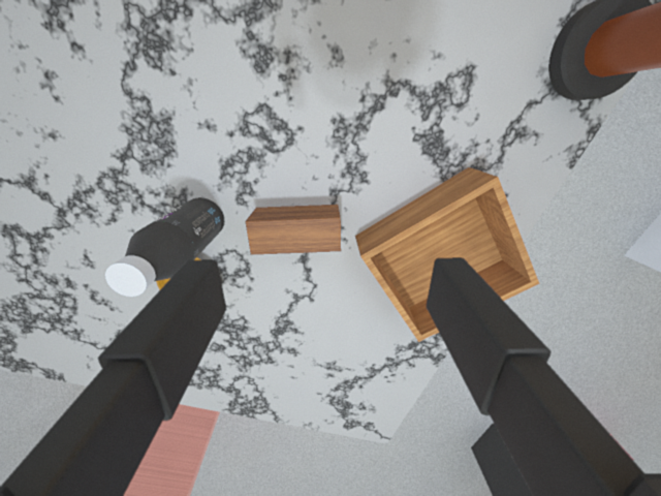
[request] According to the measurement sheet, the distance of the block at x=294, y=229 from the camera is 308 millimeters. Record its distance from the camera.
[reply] The stated value is 308 millimeters.
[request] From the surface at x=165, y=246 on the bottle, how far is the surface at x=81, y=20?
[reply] I get 245 millimeters.
